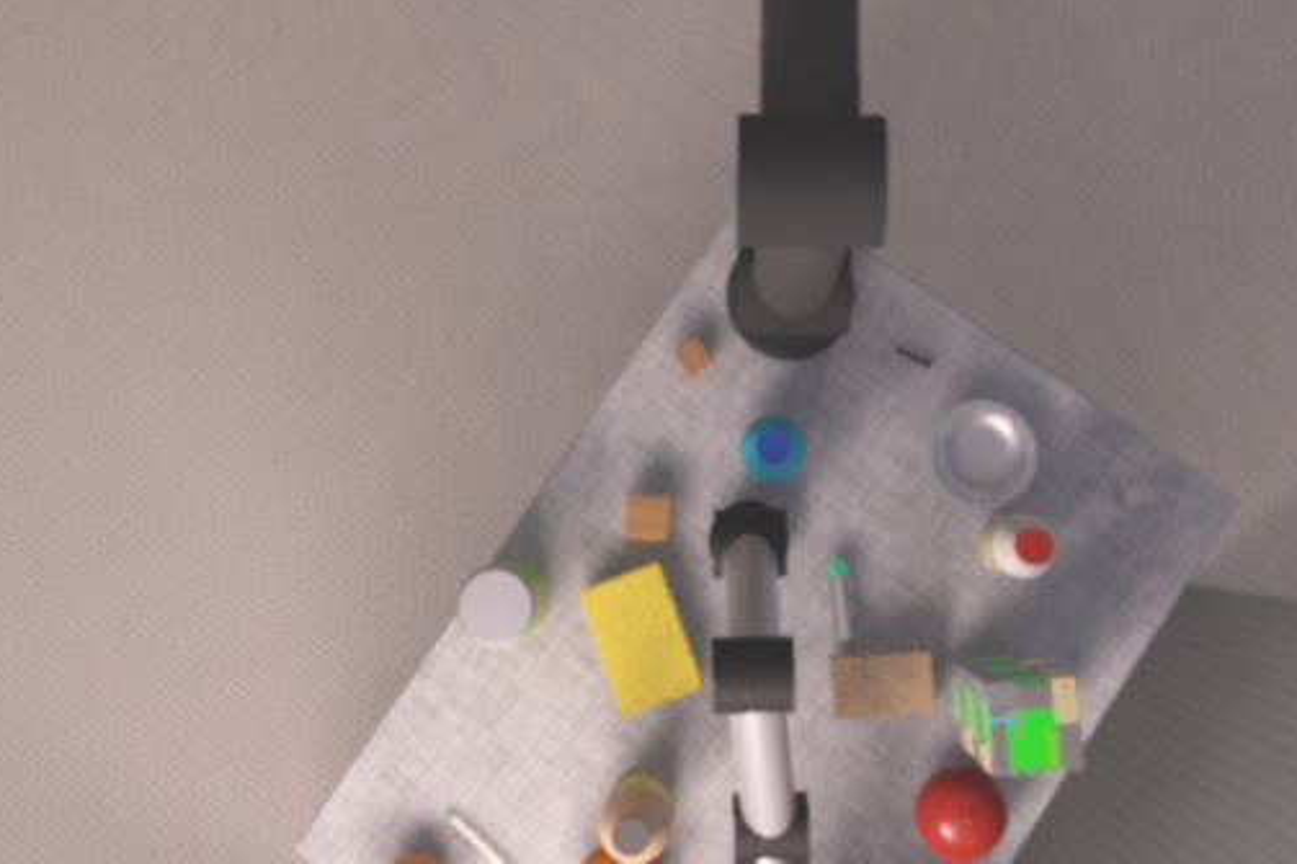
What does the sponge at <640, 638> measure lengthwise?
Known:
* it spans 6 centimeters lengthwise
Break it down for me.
True size ≈ 6.0 cm (given)
Answer: 6.0 cm
